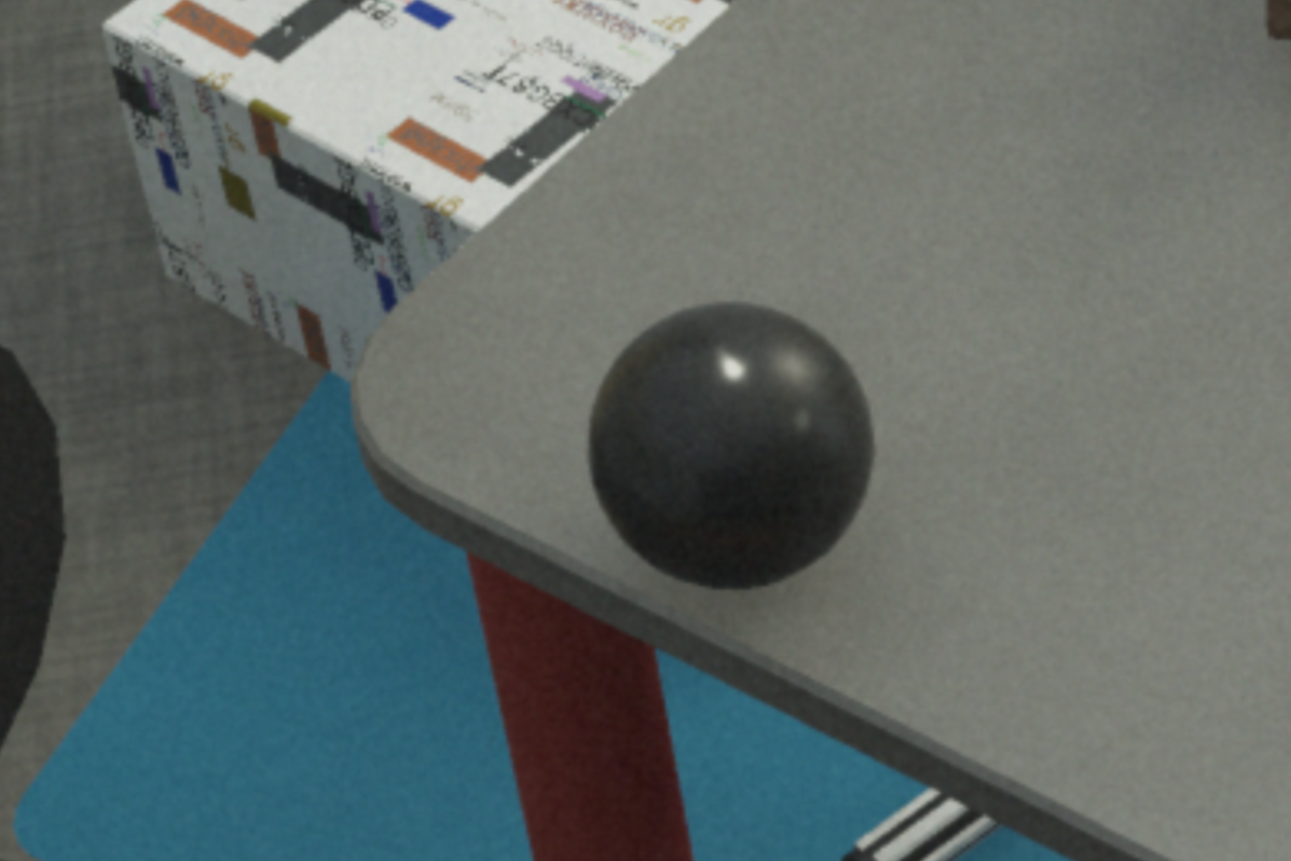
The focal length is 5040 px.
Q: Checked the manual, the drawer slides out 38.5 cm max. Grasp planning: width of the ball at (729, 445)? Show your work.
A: Depth ~ 53.1 cm
Edges: (587, 445), (872, 445)
Size in pixels = 872 - 587 = 285 px
True size = depth * size in pixels / focal length = 53.1 * 285 / 5040 = 3.0 cm
